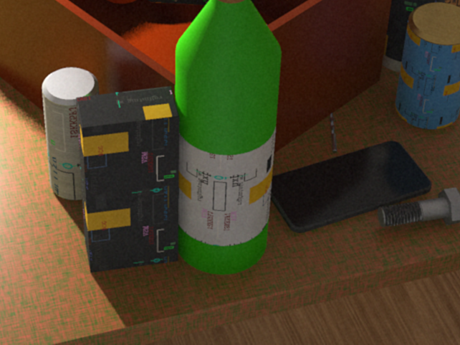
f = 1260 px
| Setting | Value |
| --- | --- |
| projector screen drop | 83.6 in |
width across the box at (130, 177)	3.4 in
